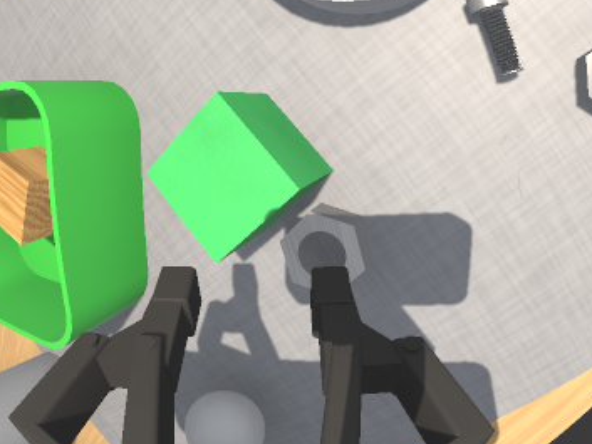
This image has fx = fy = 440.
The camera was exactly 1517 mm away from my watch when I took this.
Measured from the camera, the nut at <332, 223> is 171 mm away.
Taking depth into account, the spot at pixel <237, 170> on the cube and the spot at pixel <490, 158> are 98 mm apart.
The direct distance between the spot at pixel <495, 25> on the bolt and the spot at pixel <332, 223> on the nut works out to 98 mm.
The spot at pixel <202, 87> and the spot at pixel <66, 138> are 67 mm apart.
